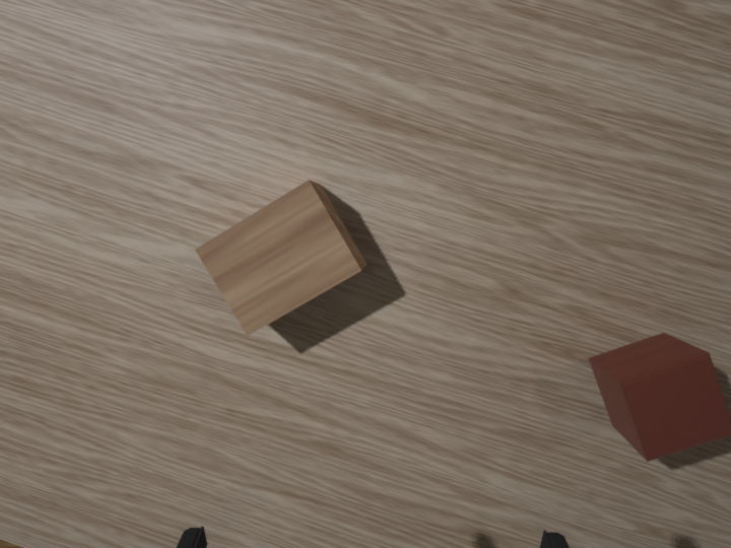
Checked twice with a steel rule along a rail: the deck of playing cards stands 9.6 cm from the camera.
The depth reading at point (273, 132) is 23.1 cm.
